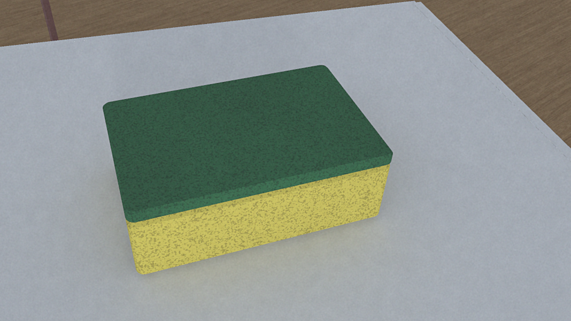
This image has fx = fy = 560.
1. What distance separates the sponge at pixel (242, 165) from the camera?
227 mm
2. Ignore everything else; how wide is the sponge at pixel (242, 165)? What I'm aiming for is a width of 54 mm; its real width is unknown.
113 mm
